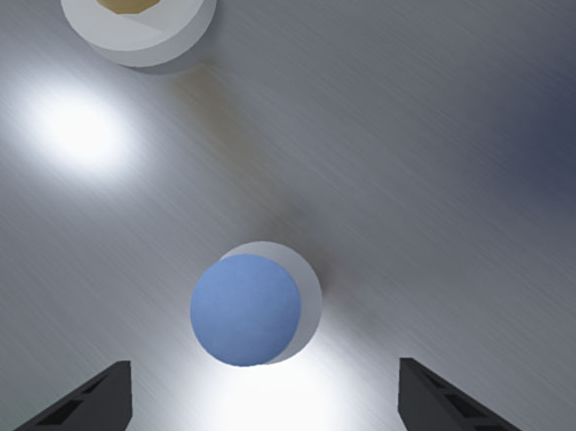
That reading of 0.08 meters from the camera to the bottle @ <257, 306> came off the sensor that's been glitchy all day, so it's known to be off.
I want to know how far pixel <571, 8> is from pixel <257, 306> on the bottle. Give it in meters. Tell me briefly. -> I get 0.249 meters.
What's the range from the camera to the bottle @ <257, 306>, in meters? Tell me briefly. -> About 0.105 meters from the camera.
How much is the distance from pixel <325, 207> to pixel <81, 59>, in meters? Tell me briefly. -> roughly 0.177 meters
